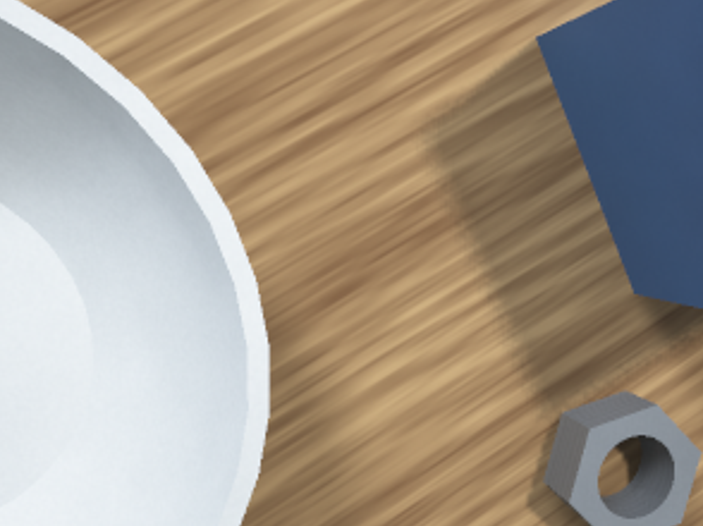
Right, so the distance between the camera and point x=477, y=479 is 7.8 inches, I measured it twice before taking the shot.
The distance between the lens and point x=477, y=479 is 7.8 inches.
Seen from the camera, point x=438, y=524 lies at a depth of 7.8 inches.
